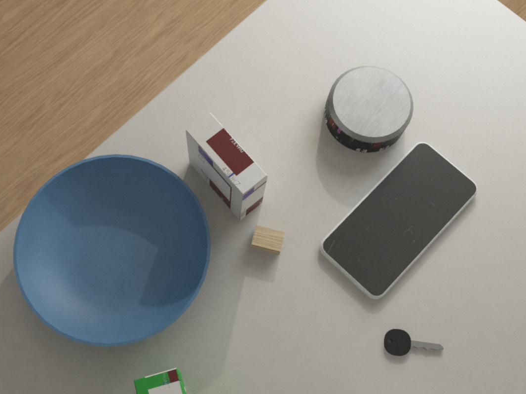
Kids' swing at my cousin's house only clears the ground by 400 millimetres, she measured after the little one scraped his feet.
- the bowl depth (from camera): 639 millimetres.
